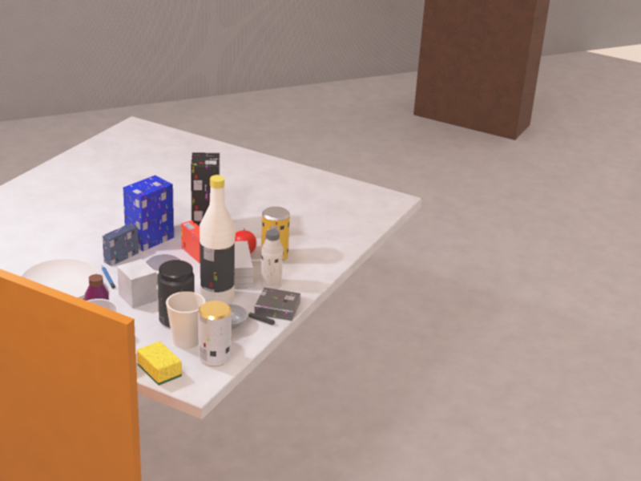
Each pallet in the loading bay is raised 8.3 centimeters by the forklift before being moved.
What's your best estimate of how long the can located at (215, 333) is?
13 centimeters
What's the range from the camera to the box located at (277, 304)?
235 centimeters
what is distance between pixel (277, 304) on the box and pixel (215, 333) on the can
25 centimeters
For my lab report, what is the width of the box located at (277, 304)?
9 centimeters
